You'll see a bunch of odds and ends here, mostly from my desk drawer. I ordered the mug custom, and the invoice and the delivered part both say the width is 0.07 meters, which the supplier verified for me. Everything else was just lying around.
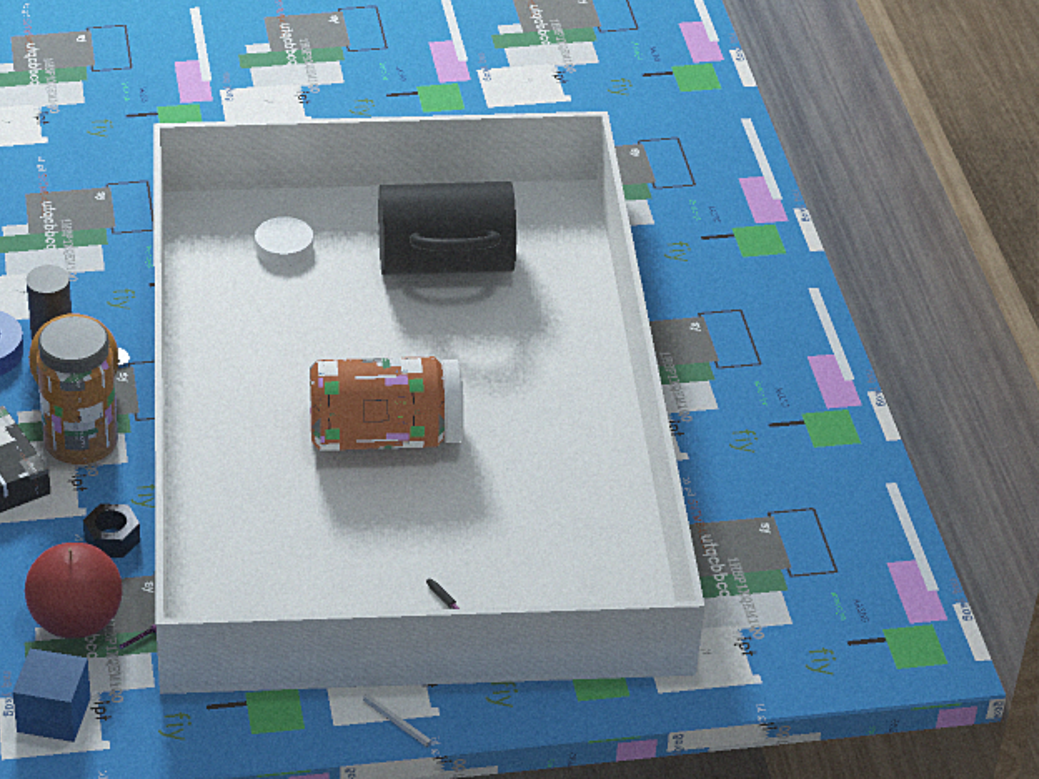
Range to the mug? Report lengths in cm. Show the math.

Actual size ≈ 7.0 cm (given)
Endpoints: (446, 184), (448, 272)
Size in pixels = √((448 - 446)² + (272 - 184)²) = 88 px
Focal length ≈ 2910 px
Depth = focal length × actual size / size in pixels = 2910 × 7.0 / 88 = 231.5 cm
